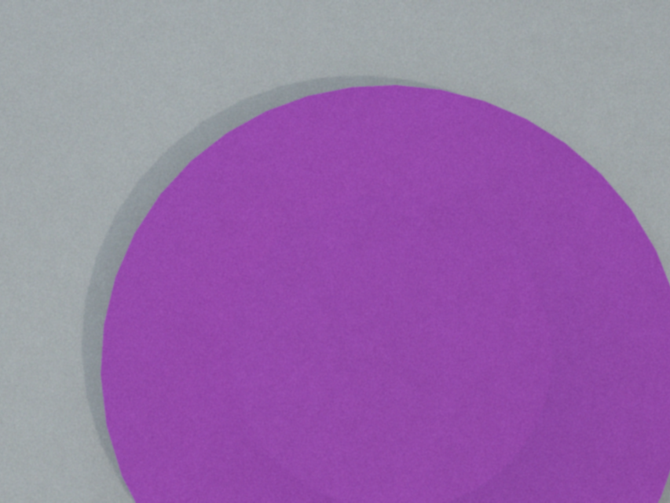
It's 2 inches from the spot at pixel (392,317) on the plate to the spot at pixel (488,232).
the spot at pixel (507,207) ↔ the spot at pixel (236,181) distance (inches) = 4.2
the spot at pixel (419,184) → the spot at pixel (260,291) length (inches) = 3
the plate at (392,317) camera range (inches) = 11
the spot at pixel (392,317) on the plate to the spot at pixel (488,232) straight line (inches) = 2
